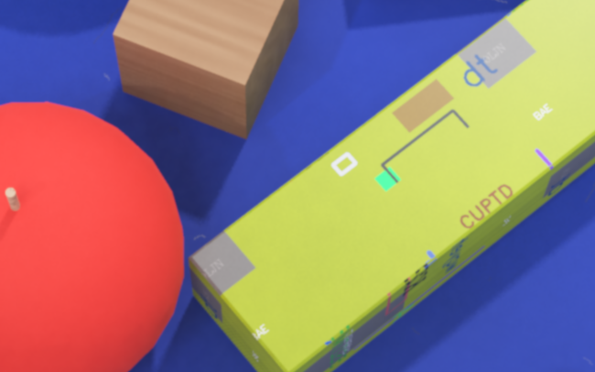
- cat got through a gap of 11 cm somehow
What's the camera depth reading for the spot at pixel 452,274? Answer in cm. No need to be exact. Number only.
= 58
